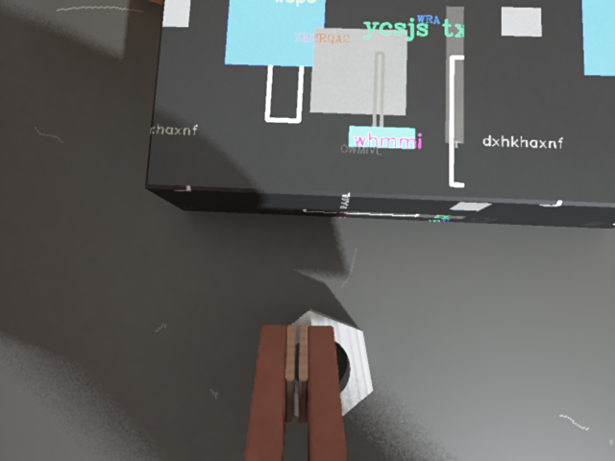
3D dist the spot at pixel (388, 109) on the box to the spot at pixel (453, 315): 6cm.
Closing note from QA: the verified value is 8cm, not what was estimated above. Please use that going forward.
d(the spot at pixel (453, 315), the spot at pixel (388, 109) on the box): 8cm.
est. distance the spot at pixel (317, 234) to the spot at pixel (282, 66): 6cm.
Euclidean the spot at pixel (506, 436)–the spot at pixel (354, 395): 6cm.
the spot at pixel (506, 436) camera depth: 16cm.
